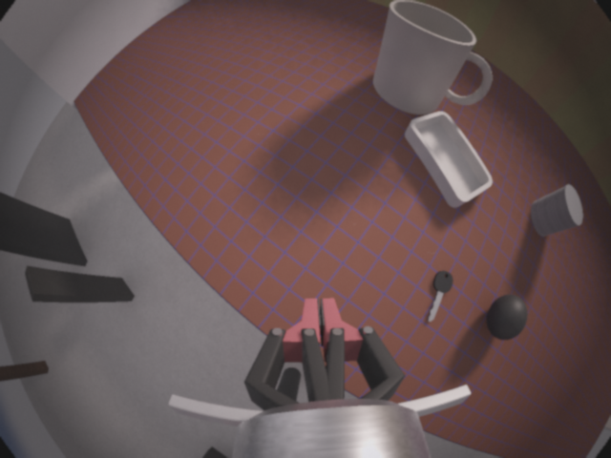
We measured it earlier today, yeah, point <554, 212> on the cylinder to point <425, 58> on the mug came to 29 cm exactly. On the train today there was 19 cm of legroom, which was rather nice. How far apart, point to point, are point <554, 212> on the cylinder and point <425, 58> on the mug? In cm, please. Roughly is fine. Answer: 29
